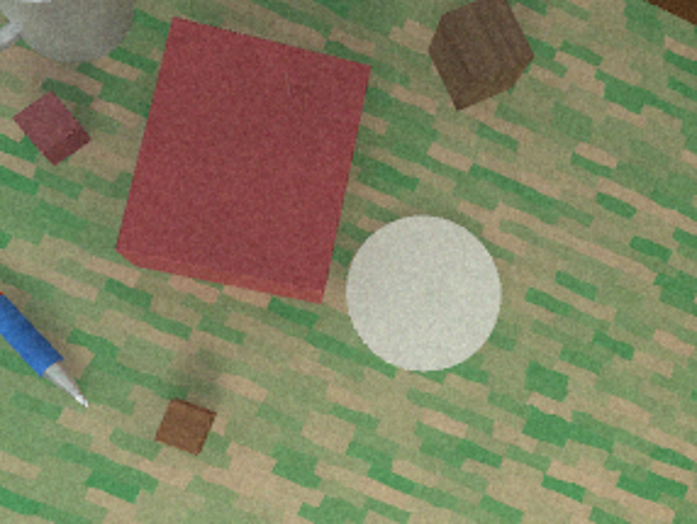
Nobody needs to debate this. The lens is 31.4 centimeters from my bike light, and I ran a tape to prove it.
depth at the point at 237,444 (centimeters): 49.2
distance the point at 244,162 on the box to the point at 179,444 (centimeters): 15.9
